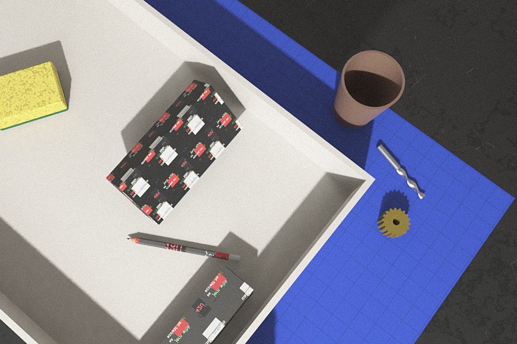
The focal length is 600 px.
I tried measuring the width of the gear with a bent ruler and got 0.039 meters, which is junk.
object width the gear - 0.036 meters.
